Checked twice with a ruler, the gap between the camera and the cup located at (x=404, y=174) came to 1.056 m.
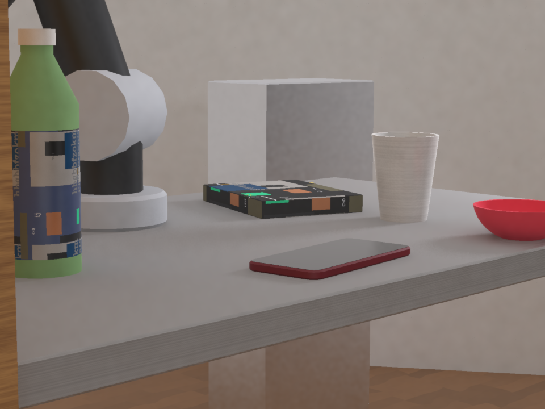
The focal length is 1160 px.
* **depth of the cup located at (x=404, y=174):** 1.056 m
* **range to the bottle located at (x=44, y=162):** 0.797 m
